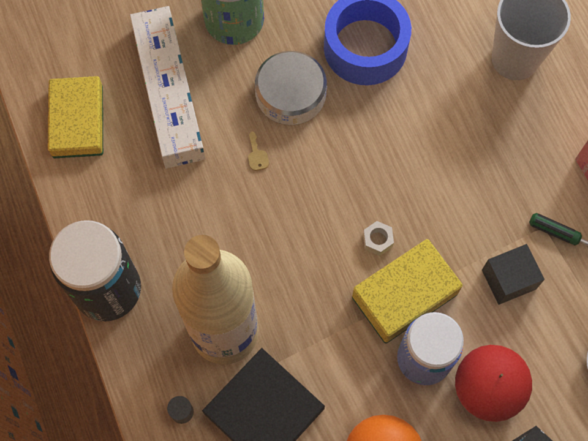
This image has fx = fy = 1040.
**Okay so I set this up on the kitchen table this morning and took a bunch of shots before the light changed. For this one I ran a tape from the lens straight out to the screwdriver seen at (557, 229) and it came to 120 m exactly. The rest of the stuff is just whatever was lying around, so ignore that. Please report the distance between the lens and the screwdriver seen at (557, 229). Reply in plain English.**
About 118.7 cm, going by the photo. Is 120 m a typo?

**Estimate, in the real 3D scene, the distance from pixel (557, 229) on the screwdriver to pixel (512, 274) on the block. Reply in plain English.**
About 8.9 cm, straight-line.

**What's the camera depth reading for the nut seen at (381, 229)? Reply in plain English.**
That's 119.4 cm.

